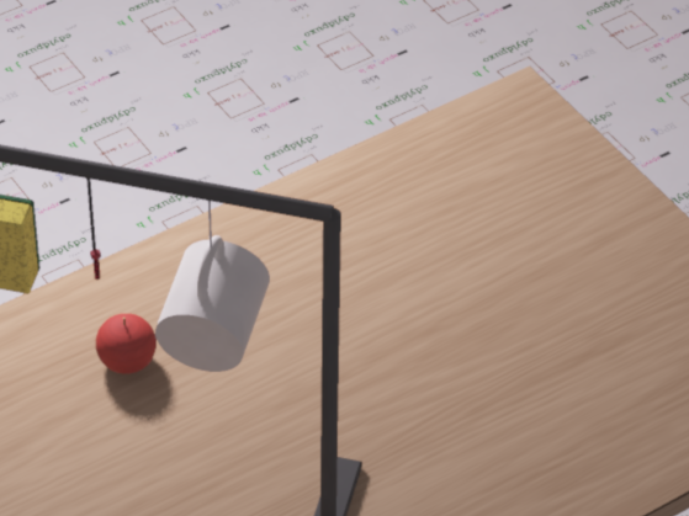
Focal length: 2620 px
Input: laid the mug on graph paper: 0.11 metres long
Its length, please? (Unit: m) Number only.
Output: 0.11
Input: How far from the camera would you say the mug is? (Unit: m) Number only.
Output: 2.17
